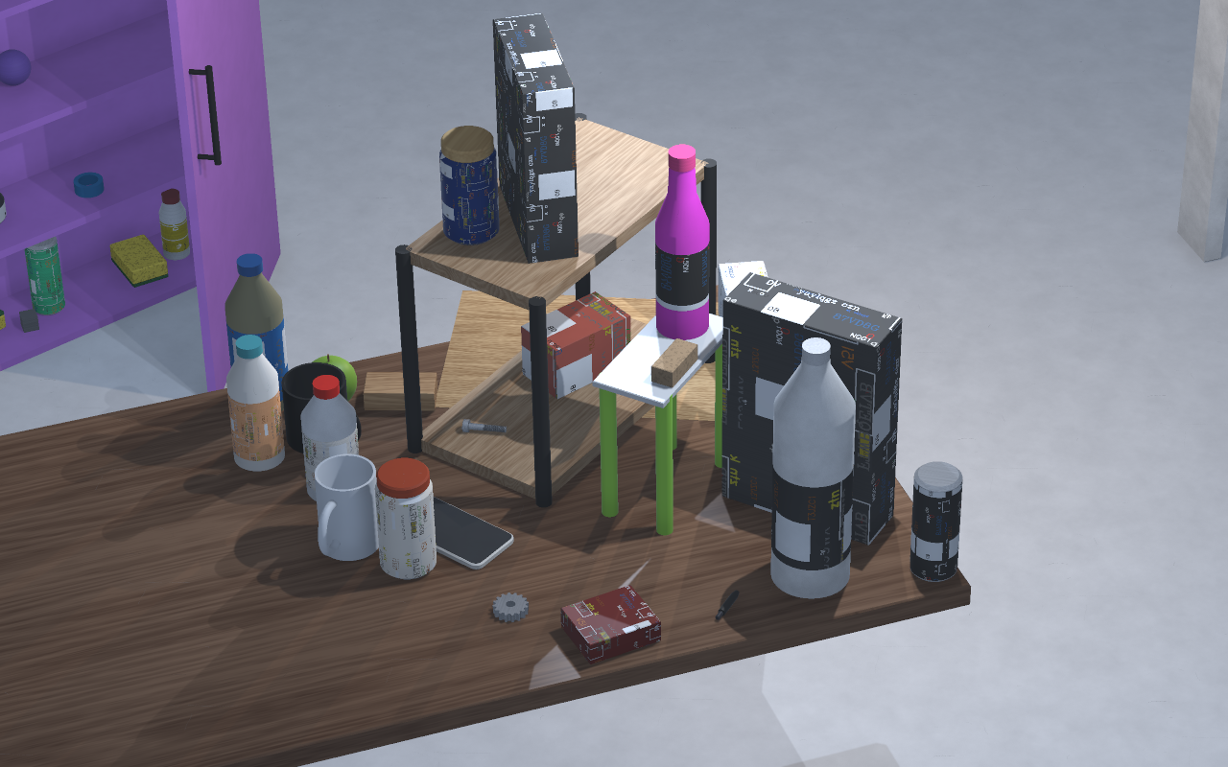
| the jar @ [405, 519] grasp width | 6 cm |
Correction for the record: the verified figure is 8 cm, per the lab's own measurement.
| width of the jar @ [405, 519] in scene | 8 cm |
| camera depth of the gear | 477 cm |
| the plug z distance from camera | 477 cm |
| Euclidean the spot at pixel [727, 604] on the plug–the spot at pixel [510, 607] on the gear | 31 cm |
